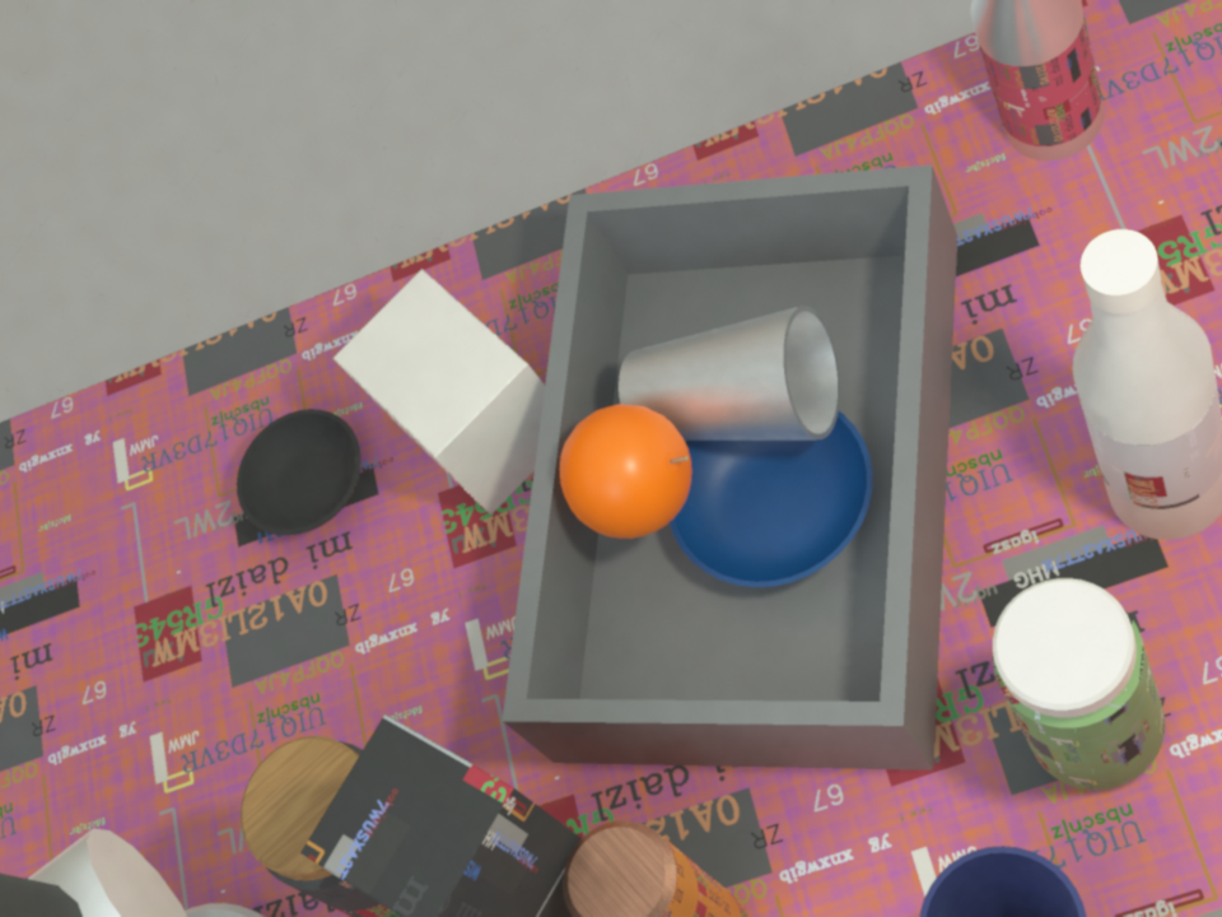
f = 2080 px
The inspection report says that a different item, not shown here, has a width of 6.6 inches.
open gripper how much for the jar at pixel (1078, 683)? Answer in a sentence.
It measures about 2.5 inches.
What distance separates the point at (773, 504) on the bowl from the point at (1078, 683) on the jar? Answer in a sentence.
It's about 10 inches.
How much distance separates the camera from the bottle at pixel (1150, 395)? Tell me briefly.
Looks like 35.4 inches.
